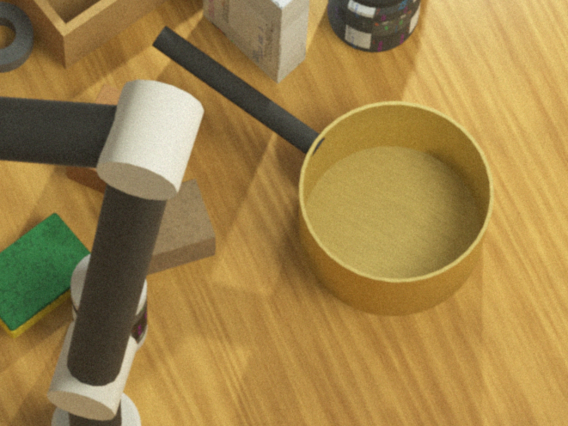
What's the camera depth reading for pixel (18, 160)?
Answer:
About 2.69 meters
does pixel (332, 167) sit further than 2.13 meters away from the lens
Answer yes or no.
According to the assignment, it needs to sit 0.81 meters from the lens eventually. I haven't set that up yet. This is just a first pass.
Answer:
Yes
